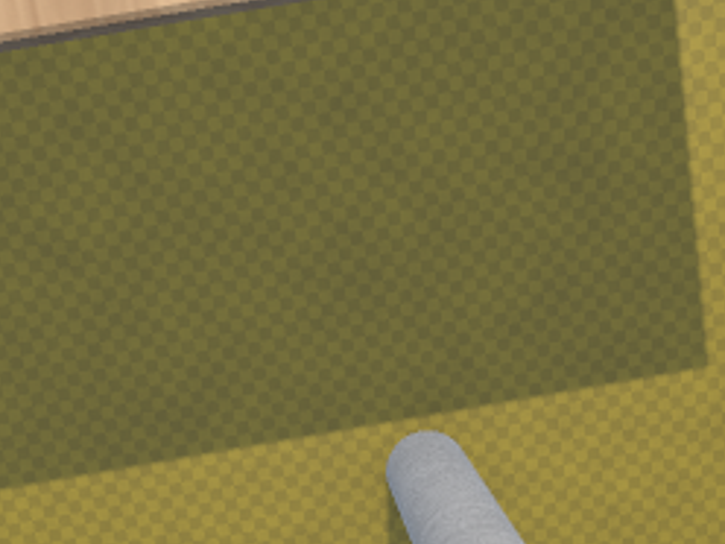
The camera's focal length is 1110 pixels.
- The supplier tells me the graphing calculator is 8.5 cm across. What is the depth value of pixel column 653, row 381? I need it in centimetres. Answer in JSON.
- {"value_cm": 123.8}
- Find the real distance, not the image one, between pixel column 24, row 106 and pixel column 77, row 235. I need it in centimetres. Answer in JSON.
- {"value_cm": 13.9}
